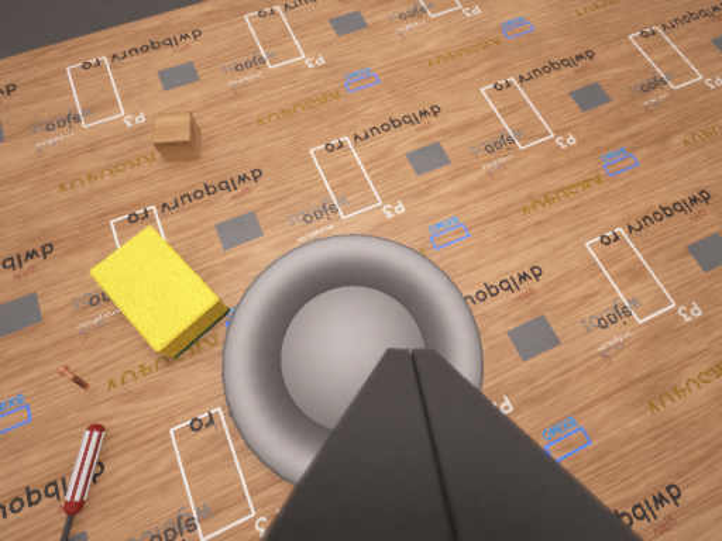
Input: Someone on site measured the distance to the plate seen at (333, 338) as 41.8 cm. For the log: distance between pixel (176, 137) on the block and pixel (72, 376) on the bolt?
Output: Approx. 26.1 cm.
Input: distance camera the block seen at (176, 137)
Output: Approx. 45.2 cm.
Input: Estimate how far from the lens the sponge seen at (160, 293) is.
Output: Approx. 38.7 cm.
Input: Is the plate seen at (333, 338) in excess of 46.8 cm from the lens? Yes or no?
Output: No.
